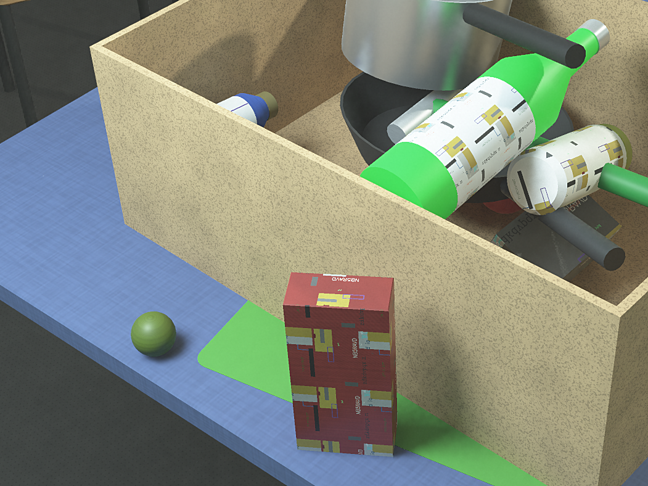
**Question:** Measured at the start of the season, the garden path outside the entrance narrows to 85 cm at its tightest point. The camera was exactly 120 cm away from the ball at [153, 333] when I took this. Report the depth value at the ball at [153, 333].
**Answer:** I'll go with the given 120 cm.

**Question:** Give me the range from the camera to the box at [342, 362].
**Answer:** Depth: 104.5 cm.

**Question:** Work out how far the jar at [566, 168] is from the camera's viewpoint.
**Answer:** 113.6 cm from the camera.

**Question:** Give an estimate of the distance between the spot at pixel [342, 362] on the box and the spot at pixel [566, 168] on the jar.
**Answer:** I get 28.1 cm.

